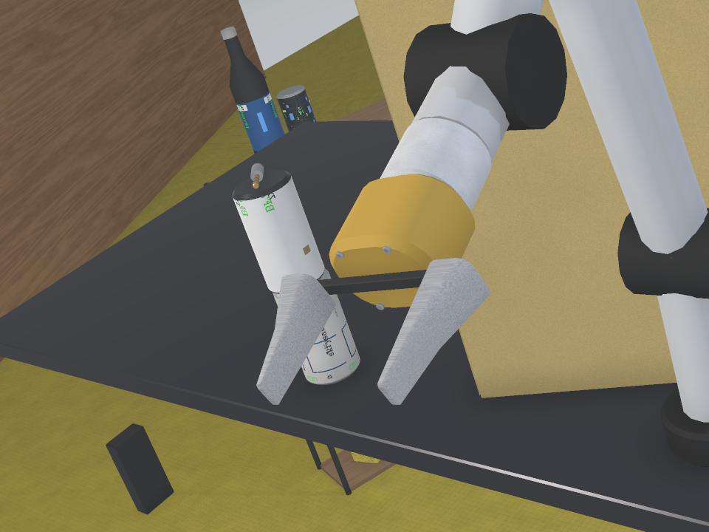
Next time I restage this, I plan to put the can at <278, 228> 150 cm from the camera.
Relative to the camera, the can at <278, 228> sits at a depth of 118 cm.
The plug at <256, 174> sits 118.7 cm from the camera.
